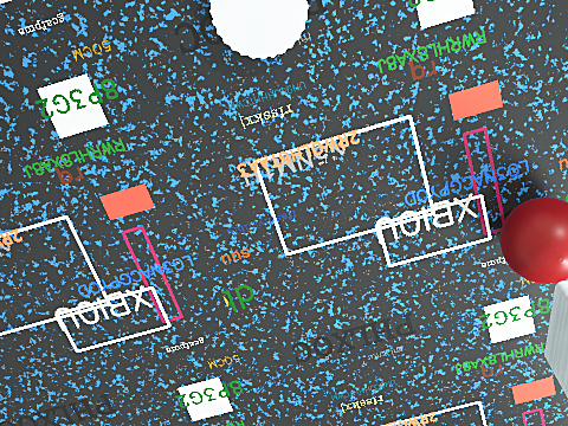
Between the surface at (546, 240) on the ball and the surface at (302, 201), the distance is 158 mm.
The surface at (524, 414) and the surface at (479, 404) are 39 mm apart.
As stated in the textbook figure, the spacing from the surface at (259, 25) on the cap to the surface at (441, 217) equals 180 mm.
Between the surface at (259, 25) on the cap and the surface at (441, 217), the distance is 180 mm.
